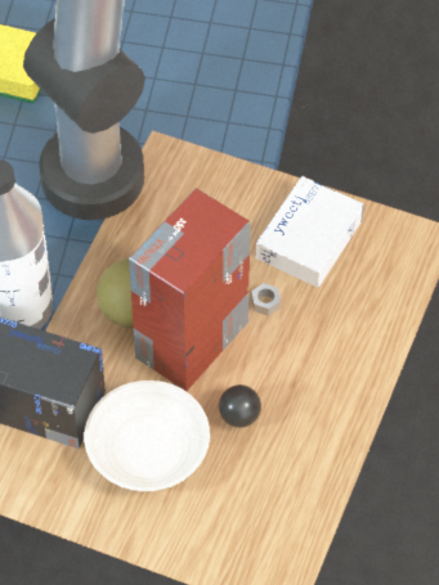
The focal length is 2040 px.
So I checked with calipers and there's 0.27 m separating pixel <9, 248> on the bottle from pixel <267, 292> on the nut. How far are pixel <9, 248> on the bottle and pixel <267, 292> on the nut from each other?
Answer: 0.27 m
